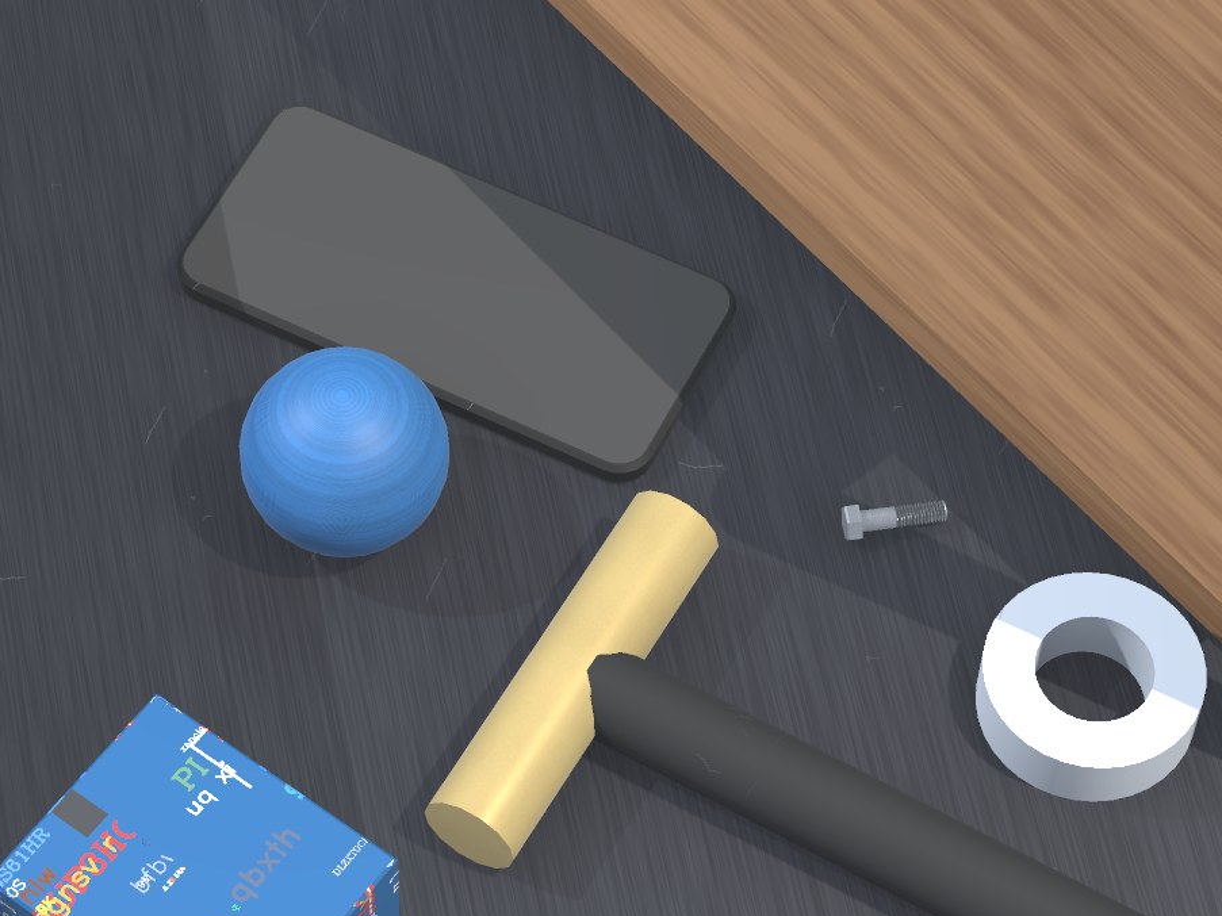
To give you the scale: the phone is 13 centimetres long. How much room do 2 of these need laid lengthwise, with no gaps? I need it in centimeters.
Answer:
Going by the figure you gave, it's 26 centimetres.
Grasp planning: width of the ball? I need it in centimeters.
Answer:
4.8 centimetres wide.
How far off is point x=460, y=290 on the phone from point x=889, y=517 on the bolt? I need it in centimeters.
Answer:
I get 12.1 centimetres.
